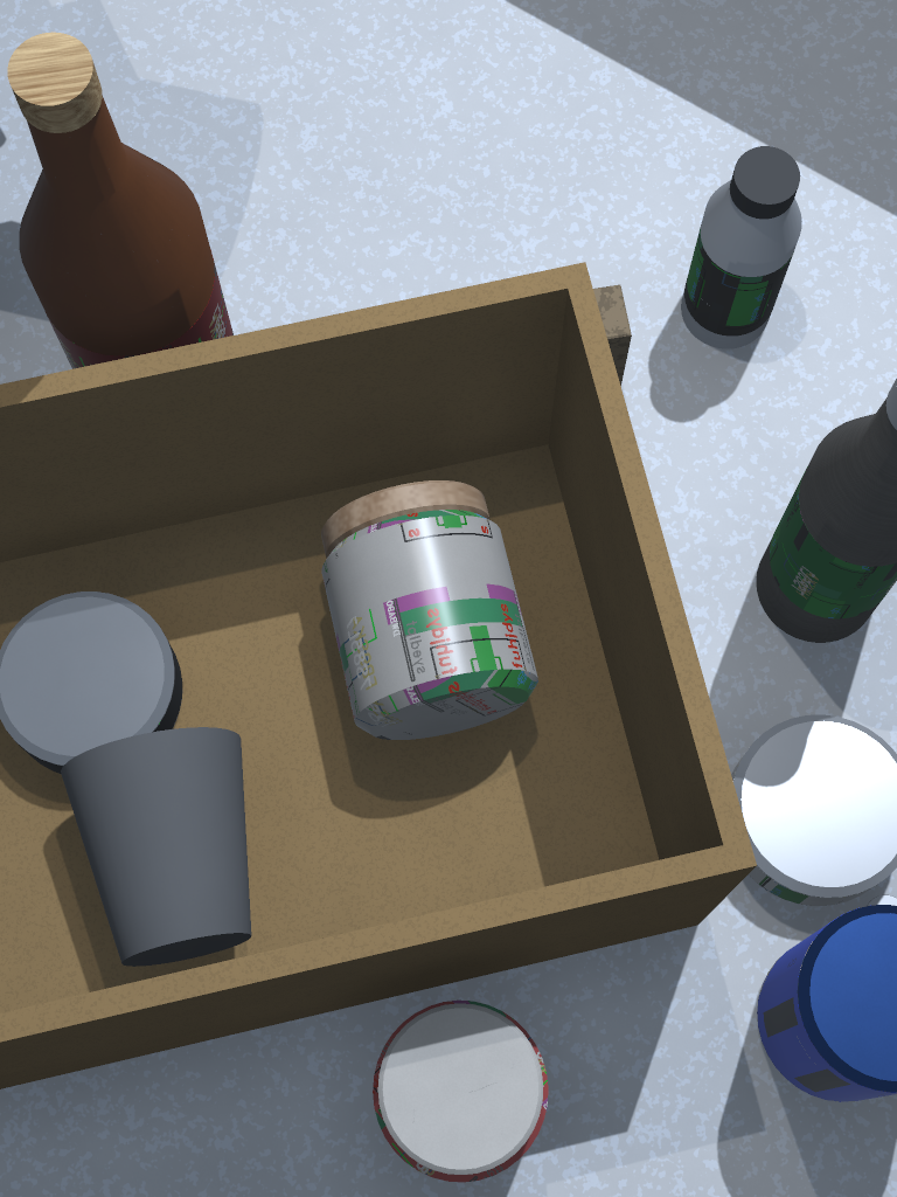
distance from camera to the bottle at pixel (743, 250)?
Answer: 83 cm
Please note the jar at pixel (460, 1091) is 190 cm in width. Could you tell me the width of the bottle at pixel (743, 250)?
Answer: 4 cm
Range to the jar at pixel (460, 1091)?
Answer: 70 cm
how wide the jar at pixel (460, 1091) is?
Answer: I think there's been a mix-up: it looks like 7 cm, not 190 cm.
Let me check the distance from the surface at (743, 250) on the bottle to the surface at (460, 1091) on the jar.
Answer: 40 cm
